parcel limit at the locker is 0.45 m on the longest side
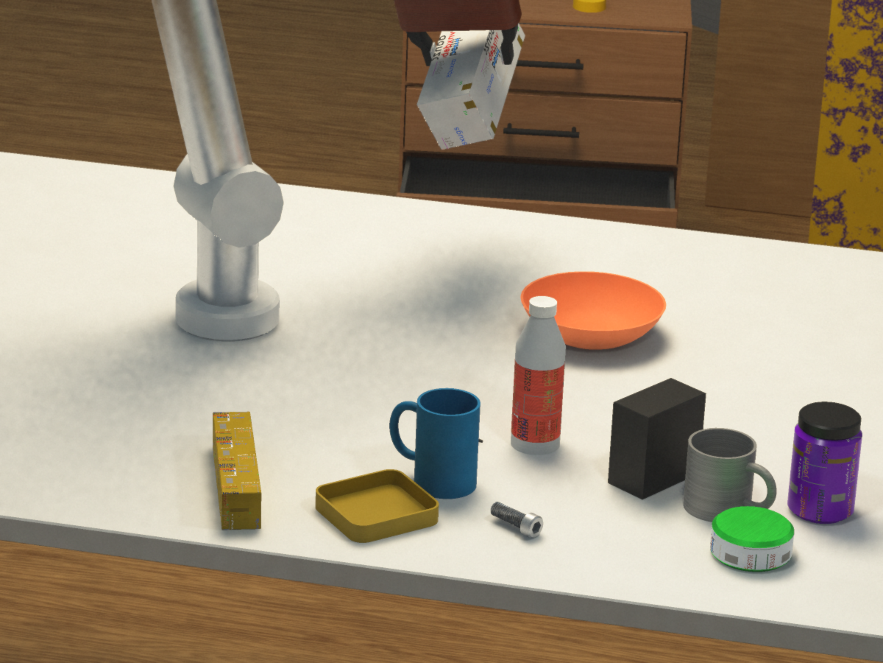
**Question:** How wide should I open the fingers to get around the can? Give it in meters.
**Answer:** about 0.08 m

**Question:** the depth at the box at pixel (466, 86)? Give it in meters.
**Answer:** about 3.39 m

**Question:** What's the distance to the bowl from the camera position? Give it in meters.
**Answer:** about 3.49 m

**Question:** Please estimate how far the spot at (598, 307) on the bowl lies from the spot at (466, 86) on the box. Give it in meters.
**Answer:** about 0.32 m

